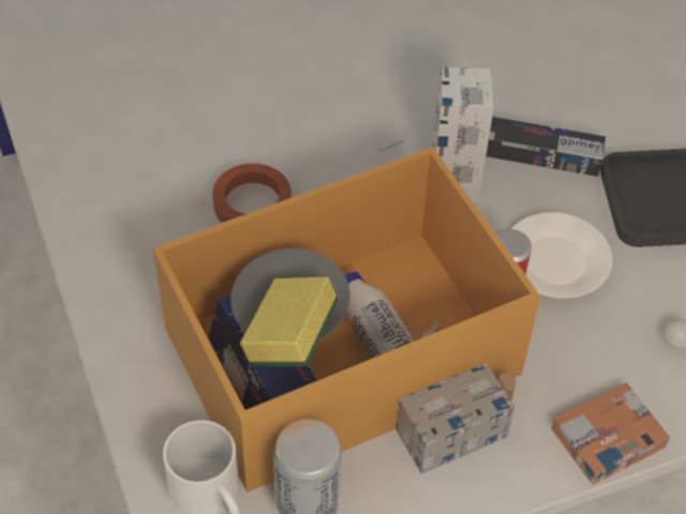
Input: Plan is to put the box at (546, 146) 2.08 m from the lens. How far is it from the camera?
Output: 1.83 m
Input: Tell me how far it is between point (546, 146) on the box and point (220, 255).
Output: 0.52 m
